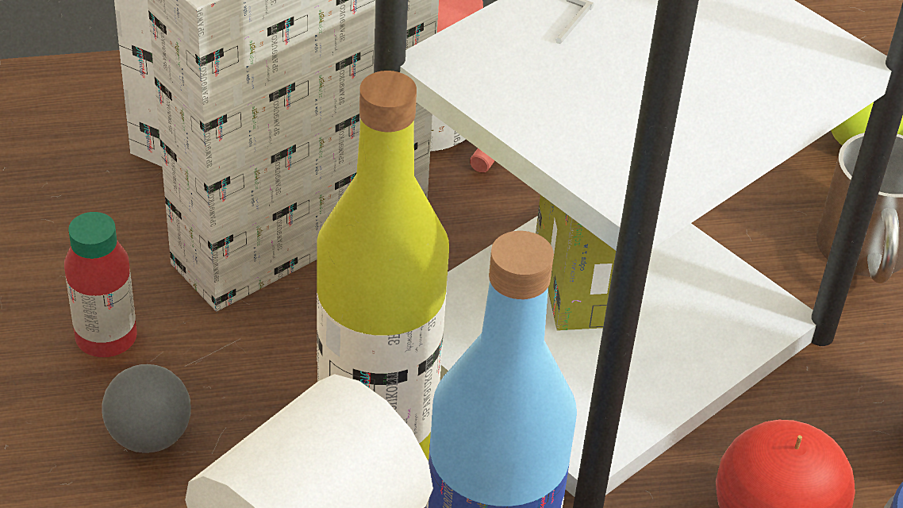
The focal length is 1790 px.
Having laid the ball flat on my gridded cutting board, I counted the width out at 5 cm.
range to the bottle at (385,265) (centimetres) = 89
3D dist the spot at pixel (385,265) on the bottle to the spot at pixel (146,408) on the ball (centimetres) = 19
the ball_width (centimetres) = 5
